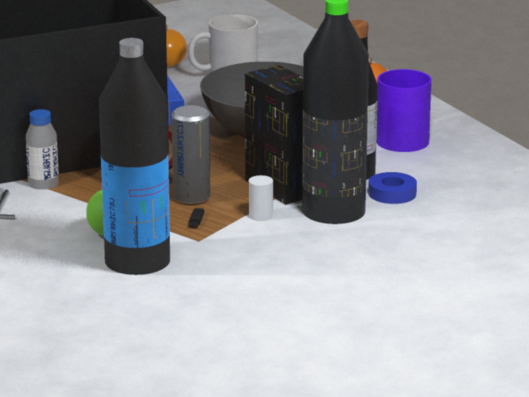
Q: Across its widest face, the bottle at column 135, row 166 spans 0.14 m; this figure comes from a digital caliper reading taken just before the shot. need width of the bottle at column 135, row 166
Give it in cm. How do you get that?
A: Actual size = 14.0 cm (from the question)
Answer: 14.0 cm
